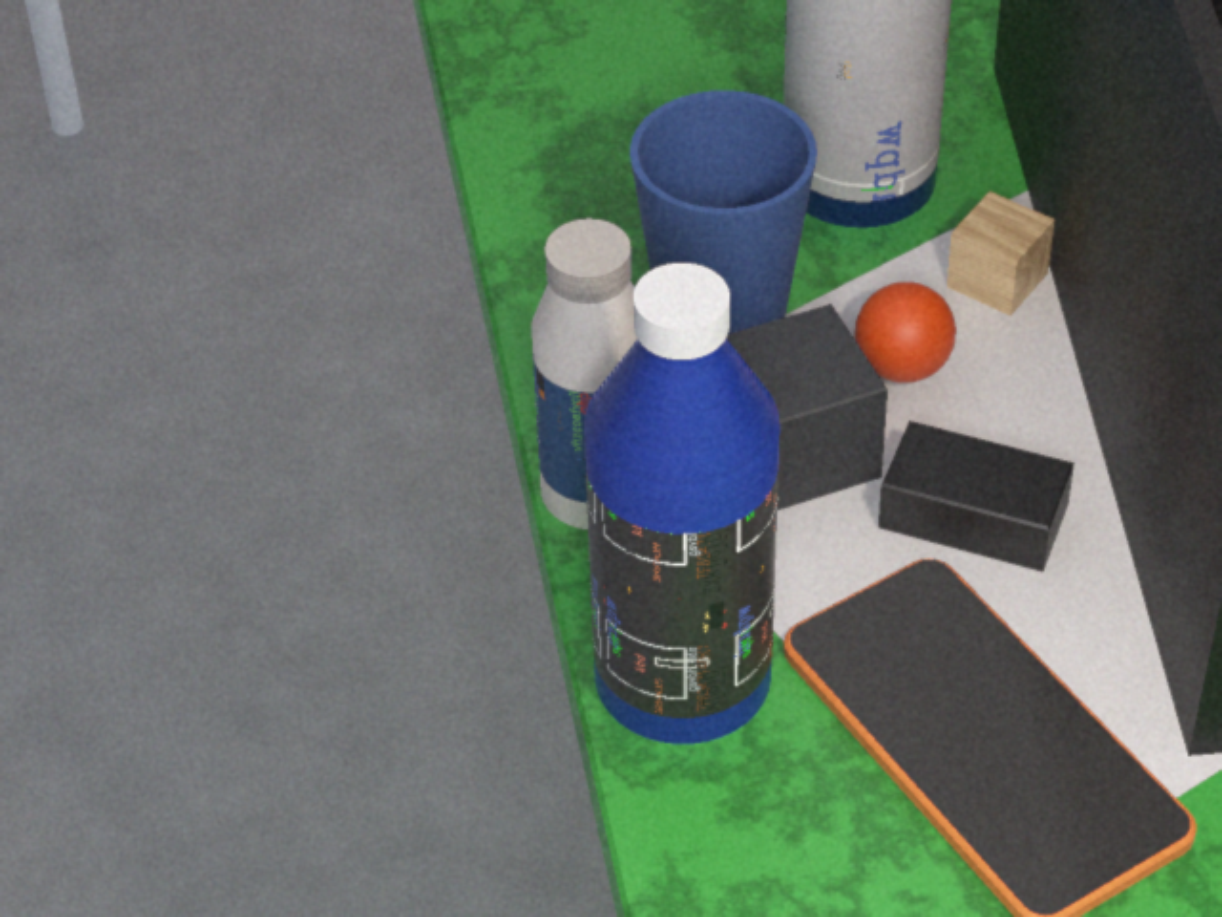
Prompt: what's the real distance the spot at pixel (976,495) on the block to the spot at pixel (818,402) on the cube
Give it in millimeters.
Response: 68 mm

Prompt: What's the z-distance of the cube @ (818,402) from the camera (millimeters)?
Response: 1048 mm

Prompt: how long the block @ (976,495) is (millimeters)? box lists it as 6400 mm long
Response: That 6400 mm doesn't fit this picture. I'd estimate 66 mm.

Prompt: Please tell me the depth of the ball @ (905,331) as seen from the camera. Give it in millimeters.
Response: 1095 mm

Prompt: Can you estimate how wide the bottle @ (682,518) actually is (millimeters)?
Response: 62 mm

